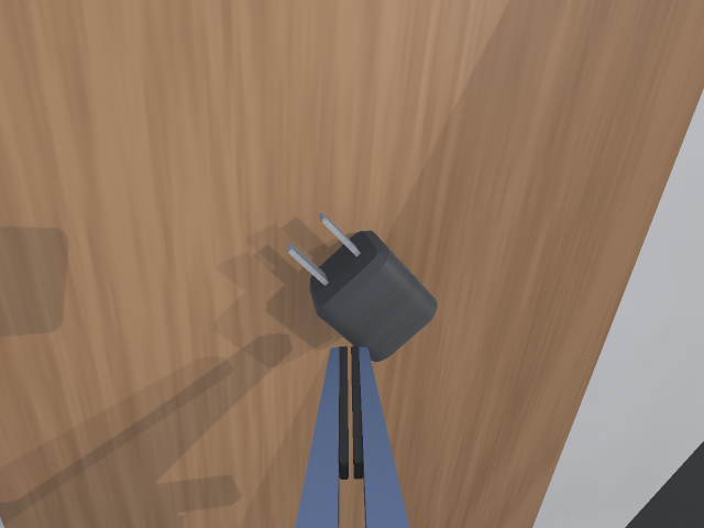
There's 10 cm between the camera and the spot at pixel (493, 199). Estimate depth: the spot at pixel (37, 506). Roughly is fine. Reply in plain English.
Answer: The depth is 11 cm.
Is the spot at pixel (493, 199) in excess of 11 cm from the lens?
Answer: no
